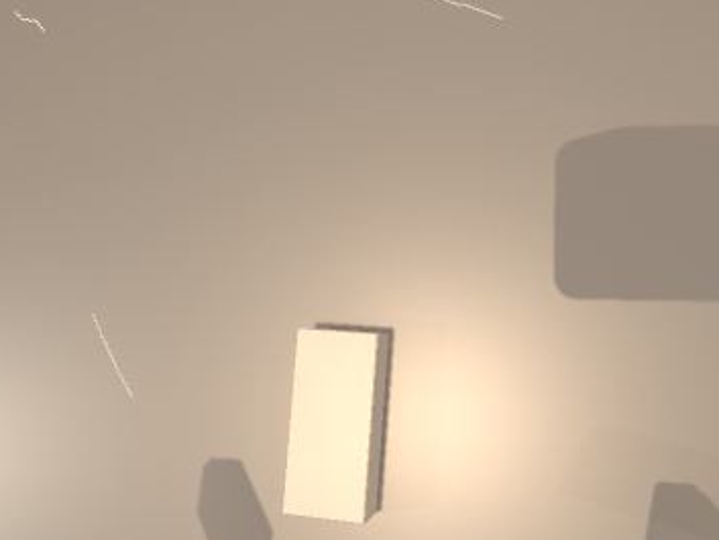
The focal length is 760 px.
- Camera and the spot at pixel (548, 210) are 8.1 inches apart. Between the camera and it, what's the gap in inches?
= 8.1
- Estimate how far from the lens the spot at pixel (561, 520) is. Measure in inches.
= 7.8
